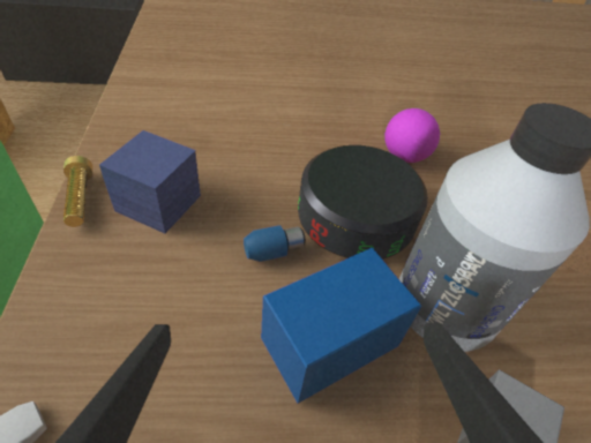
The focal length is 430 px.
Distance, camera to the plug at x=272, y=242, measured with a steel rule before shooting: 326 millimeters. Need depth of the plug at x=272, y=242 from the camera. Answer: 326 millimeters
